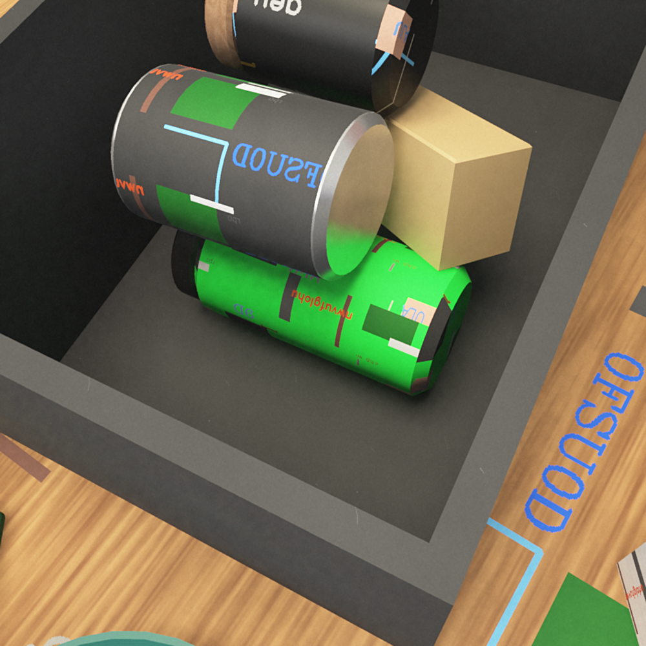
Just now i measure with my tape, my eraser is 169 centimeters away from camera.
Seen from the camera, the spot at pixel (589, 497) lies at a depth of 35 centimeters.
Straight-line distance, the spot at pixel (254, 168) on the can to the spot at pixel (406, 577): 17 centimeters.
